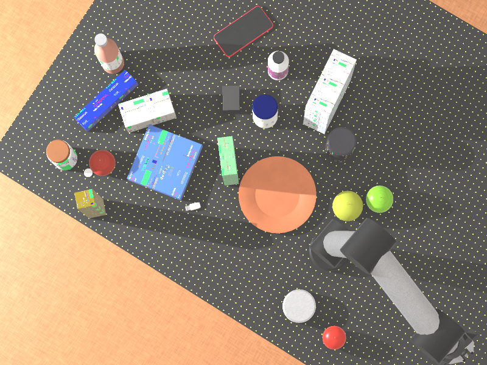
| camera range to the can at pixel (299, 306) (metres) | 2.95 |
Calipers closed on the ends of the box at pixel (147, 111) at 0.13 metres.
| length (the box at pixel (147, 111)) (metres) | 0.13 |
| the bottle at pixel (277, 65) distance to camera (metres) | 2.89 |
